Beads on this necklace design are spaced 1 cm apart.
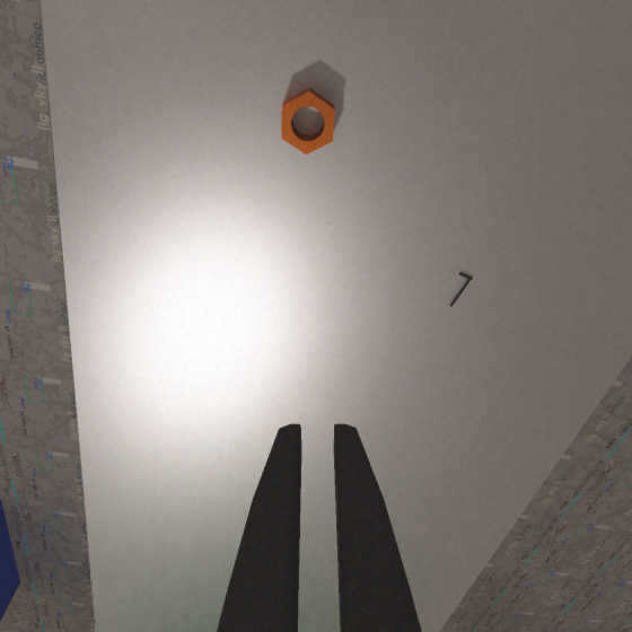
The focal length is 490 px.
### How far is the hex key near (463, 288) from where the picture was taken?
approx. 45.6 cm

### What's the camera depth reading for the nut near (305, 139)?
approx. 37.1 cm

